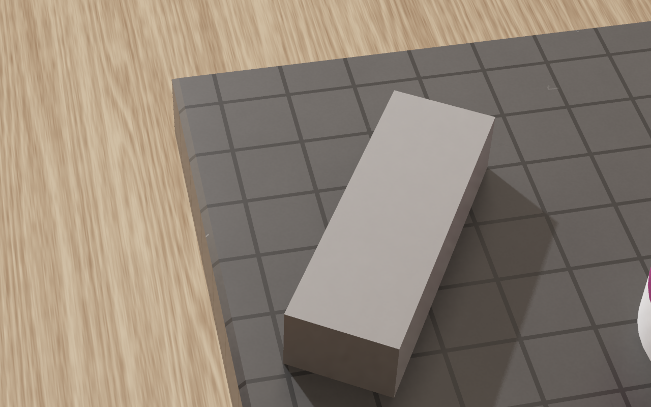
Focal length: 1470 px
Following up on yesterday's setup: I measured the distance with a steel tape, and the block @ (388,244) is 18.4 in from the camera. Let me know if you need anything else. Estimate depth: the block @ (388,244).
18.4 in.
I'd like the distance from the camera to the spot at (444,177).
About 19.2 in.
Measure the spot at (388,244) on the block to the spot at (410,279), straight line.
About 0.6 in.
